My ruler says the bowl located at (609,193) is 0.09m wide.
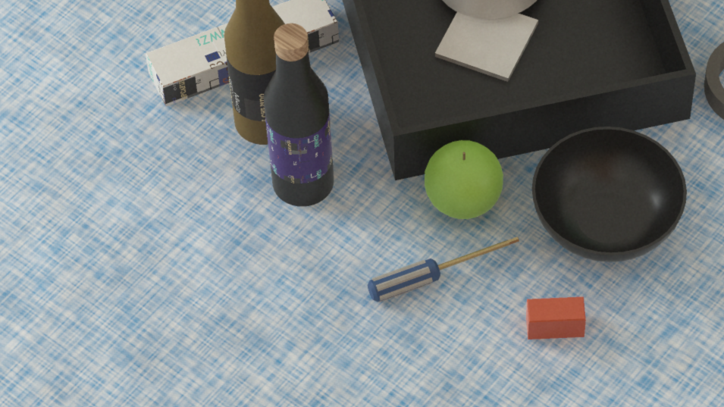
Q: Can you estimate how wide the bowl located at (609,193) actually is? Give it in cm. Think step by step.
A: Real size ≈ 9.0 cm (your figure)
Answer: 9.0 cm
